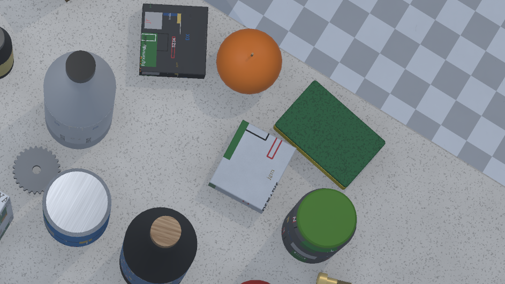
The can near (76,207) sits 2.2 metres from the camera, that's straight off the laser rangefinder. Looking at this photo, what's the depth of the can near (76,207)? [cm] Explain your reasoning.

Distance ≈ 220.0 cm (from the question)
There's nothing to calculate: the depth is 220.0 cm.
